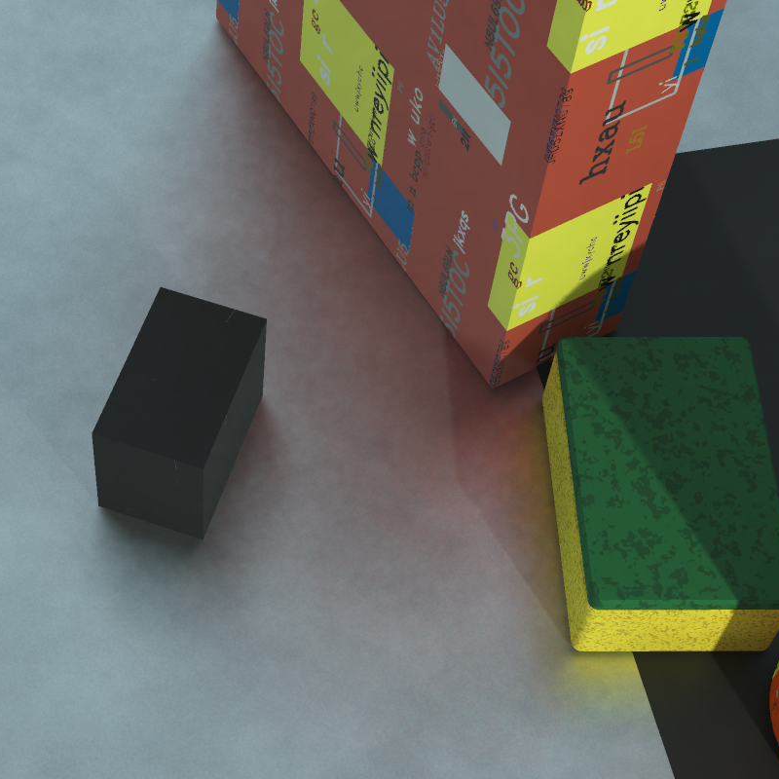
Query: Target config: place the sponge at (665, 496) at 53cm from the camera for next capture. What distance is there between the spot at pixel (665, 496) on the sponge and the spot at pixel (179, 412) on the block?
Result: 15.8cm
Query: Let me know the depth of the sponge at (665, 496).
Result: 59.2cm
